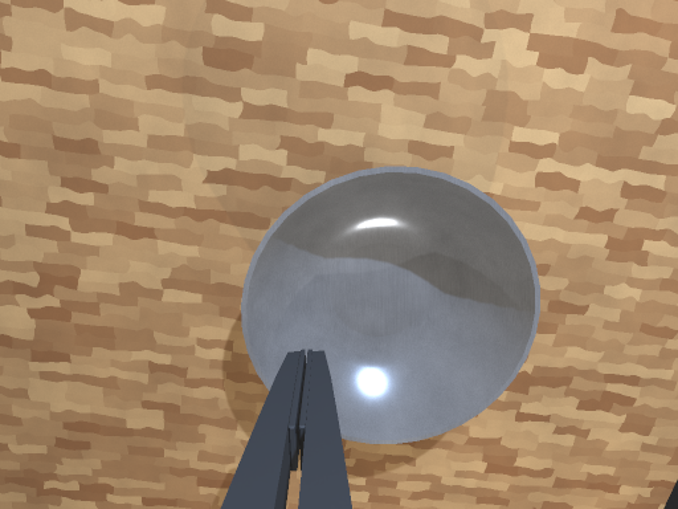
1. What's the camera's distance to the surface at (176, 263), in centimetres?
23.2
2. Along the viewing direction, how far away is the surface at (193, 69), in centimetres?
20.2
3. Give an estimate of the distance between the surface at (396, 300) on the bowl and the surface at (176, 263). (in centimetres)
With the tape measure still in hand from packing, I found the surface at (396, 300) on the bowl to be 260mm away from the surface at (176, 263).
26
